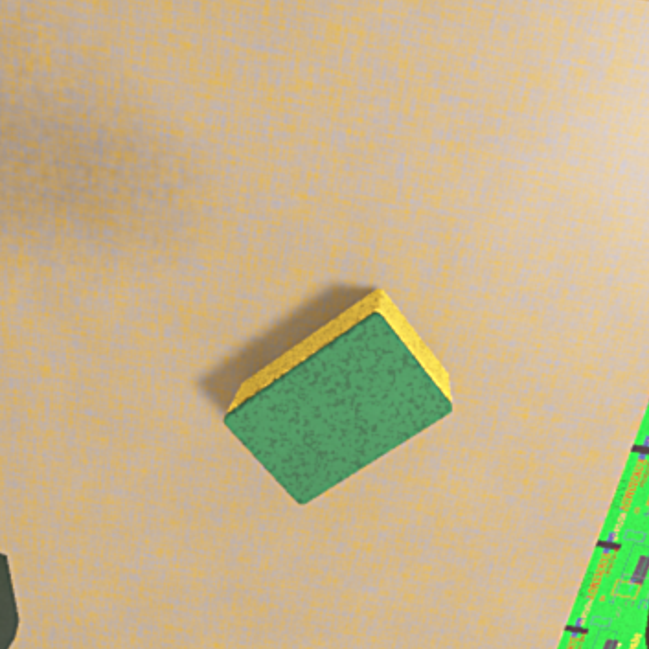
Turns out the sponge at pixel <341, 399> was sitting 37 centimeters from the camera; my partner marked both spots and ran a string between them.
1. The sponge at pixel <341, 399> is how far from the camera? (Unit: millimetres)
370 millimetres
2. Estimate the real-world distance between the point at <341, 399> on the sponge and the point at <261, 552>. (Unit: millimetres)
160 millimetres
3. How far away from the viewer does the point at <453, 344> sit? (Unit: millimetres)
400 millimetres
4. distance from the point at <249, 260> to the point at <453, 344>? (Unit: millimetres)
129 millimetres
